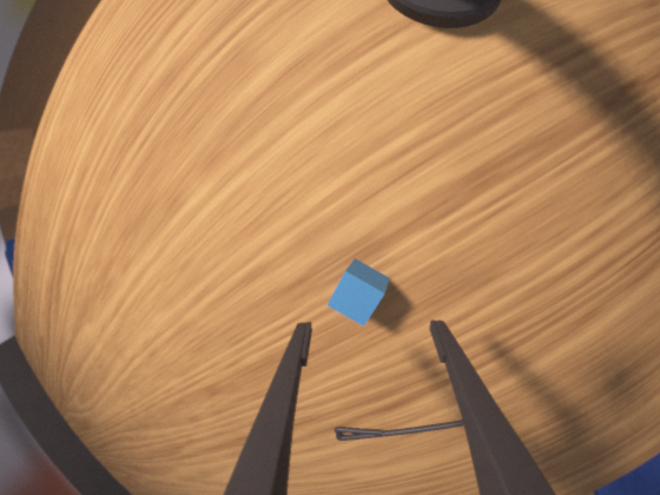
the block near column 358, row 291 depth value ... 19.2cm
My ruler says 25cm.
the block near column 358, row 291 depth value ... 25cm
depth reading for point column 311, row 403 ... 35.2cm
